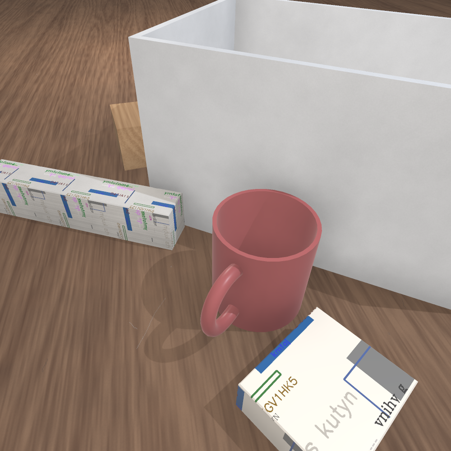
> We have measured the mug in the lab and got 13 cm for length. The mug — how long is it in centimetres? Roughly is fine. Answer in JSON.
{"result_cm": 13}
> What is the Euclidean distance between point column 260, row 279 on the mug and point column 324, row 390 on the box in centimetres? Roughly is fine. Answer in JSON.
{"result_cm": 9}
